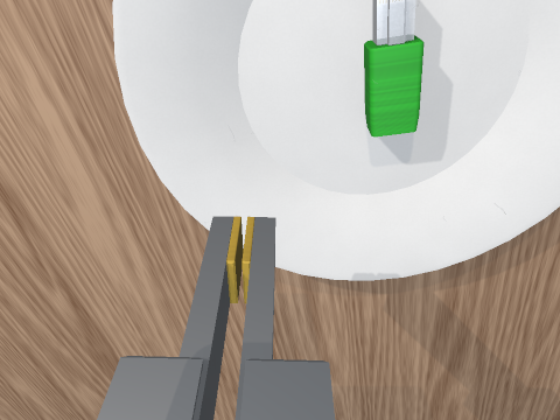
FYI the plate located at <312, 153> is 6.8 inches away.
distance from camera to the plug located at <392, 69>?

5.4 inches

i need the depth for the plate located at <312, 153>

6.8 inches

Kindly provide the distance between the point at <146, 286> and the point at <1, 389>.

7 inches

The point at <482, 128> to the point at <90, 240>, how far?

7.9 inches

